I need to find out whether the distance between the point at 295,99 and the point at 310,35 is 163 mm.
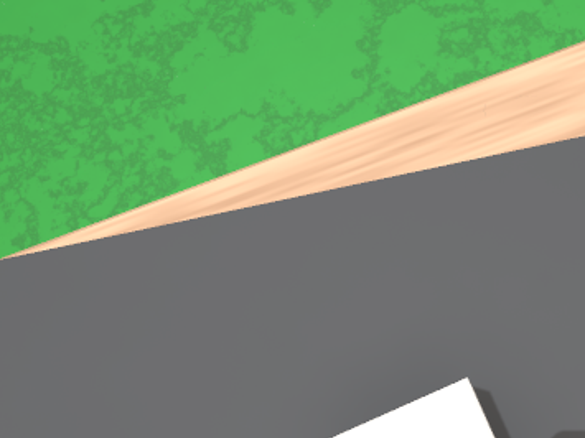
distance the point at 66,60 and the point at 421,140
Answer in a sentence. My estimate is 1302 mm.
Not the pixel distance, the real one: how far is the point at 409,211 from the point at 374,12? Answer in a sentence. It's about 1139 mm.
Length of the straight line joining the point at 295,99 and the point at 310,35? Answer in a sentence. The distance is about 123 mm.
